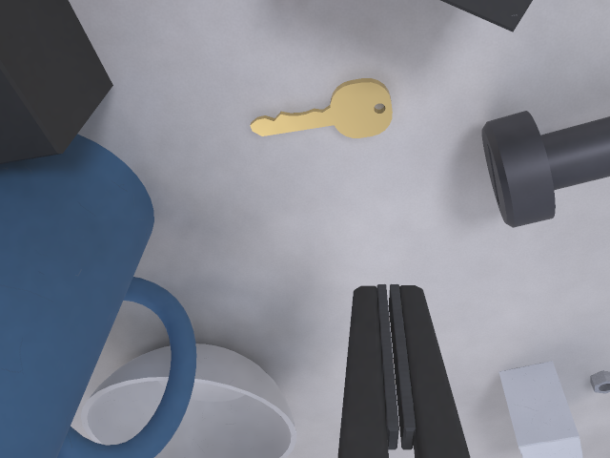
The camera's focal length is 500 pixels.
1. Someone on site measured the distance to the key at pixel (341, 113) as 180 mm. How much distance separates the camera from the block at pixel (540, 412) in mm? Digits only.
264
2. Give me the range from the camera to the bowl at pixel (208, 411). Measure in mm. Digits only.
321
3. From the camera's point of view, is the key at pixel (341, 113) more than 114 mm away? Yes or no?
yes
